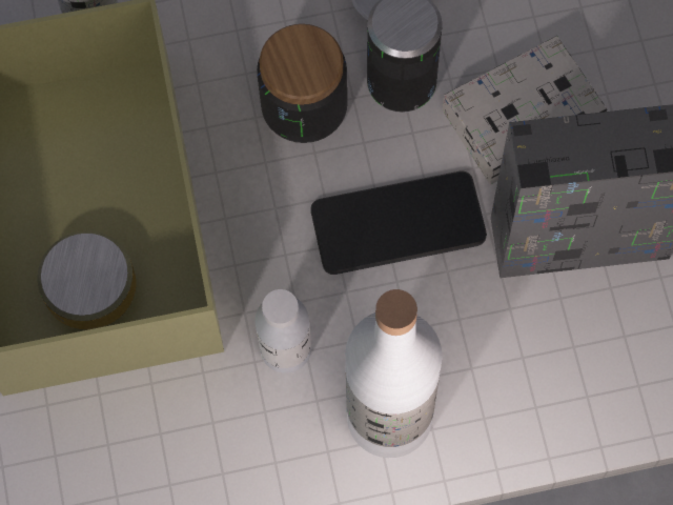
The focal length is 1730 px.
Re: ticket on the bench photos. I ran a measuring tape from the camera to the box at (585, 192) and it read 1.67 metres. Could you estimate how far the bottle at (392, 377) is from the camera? about 1.58 metres
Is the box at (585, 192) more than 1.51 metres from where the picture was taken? yes
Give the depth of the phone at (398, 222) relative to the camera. about 1.9 metres
